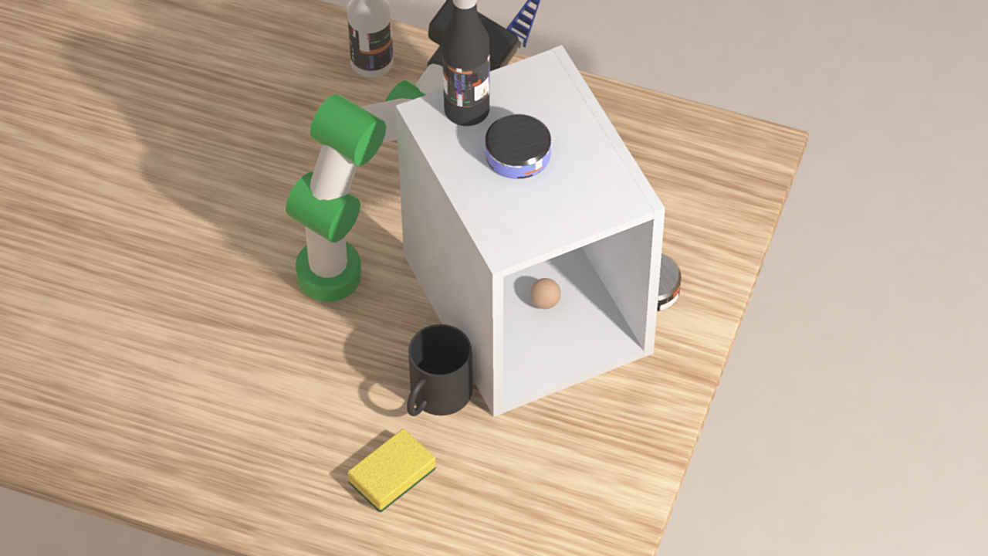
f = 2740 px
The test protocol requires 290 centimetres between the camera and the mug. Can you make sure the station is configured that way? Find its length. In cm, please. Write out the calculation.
Depth ~ 368.1 cm
Edge pixels: (439, 324), (439, 415)
Size in the image = 415 - 324 = 91 px
Actual size = depth * size in the image / focal length = 368.1 * 91 / 2740 = 12.2 cm
